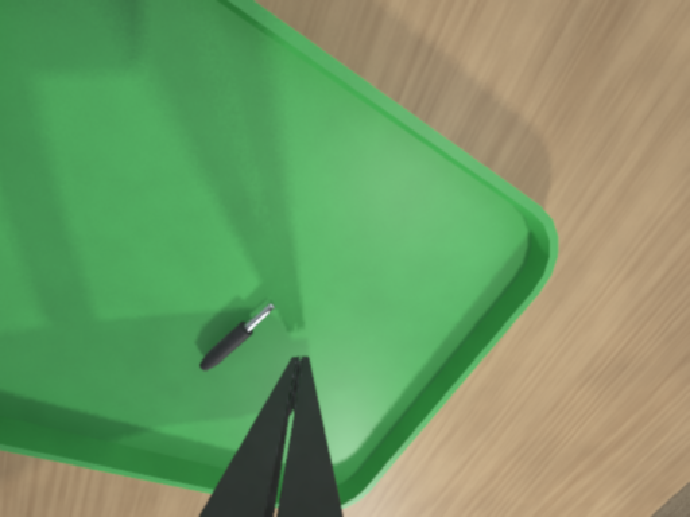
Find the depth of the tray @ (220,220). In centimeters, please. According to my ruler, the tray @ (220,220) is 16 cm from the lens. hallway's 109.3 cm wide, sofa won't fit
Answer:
16 cm
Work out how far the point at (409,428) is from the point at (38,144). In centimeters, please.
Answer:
approx. 25.9 cm
